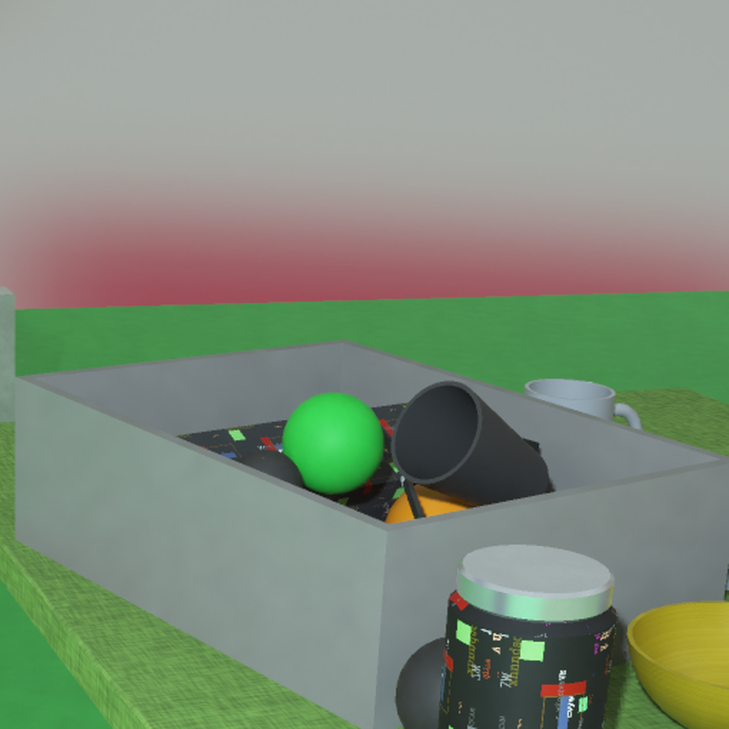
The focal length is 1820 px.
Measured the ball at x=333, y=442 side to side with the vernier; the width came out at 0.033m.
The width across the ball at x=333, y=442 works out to 0.033m.
